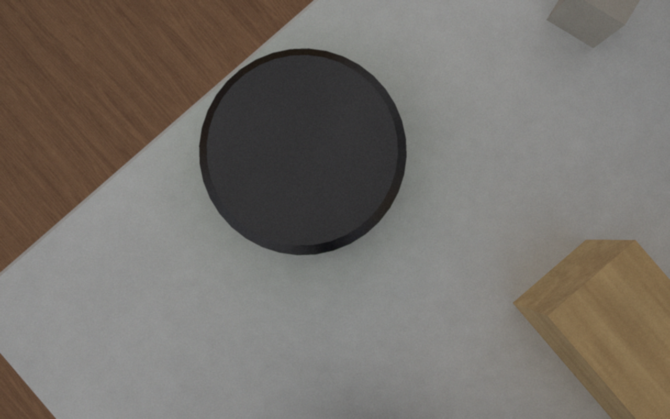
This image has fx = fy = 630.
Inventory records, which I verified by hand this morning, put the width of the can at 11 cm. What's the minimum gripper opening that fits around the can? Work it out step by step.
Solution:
True span ≈ 11.0 cm (given)
Answer: 11.0 cm
